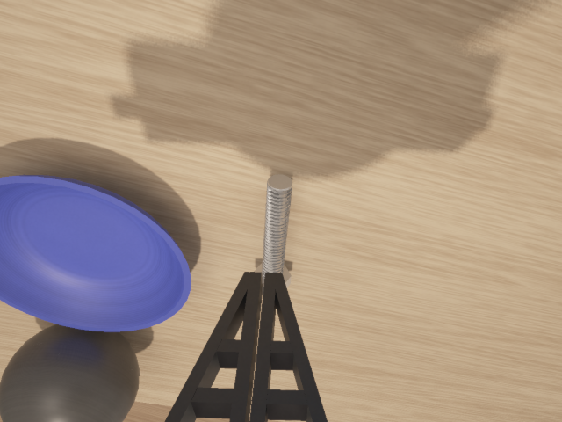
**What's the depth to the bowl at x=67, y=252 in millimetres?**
207 millimetres

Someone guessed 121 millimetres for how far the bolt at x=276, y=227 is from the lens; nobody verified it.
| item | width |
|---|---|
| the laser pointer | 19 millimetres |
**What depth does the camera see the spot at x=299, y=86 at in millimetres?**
148 millimetres

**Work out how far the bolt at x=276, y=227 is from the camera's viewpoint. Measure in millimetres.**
177 millimetres

